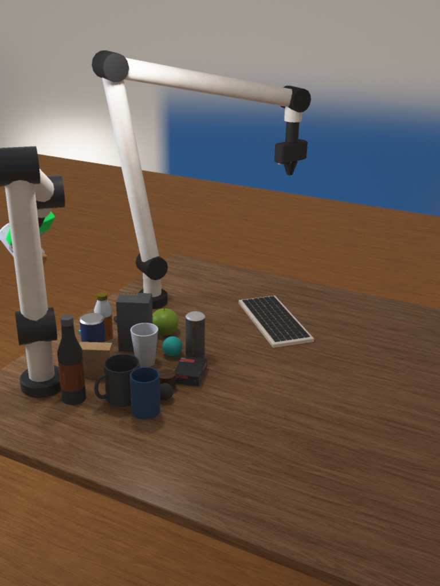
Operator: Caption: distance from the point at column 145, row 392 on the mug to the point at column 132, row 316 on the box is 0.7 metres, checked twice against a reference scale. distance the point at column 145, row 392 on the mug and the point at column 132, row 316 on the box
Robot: 0.7 metres
